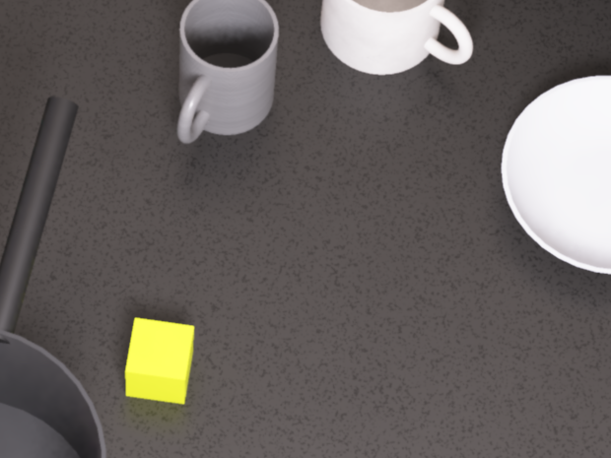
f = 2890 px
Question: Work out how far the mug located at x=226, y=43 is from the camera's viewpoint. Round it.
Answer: roughly 7 ft

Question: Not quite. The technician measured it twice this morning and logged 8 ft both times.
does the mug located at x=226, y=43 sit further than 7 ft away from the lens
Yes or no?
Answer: yes

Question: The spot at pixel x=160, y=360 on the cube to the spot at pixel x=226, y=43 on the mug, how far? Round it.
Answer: roughly 1 ft

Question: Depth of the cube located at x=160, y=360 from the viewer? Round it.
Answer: roughly 7 ft

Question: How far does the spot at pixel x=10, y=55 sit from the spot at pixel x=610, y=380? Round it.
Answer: roughly 2 ft

